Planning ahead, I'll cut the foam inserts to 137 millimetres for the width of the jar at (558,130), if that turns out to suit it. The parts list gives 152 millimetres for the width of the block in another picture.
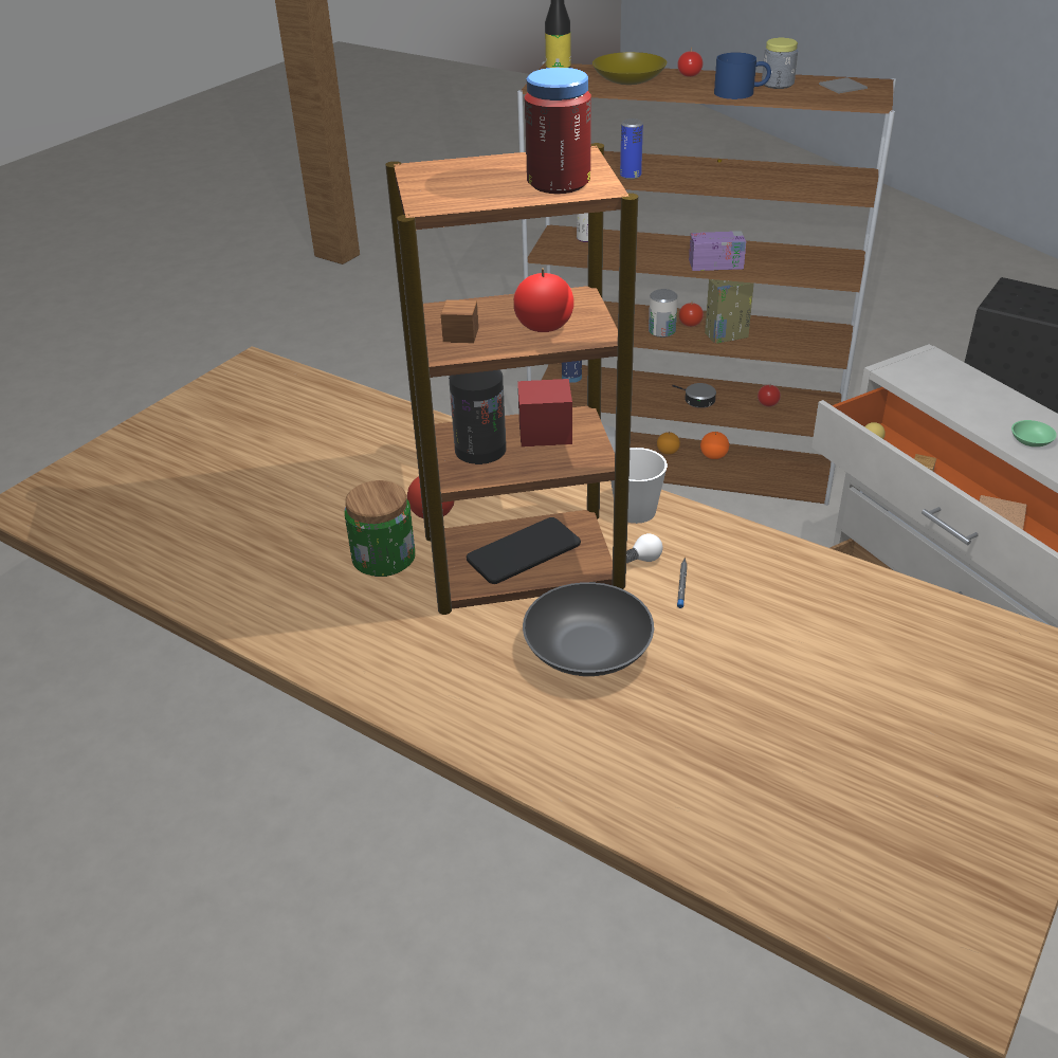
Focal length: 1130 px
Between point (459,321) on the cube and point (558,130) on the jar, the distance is 243 millimetres.
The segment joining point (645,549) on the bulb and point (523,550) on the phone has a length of 166 millimetres.
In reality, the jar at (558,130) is 65 millimetres wide.
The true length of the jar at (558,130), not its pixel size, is 121 millimetres.
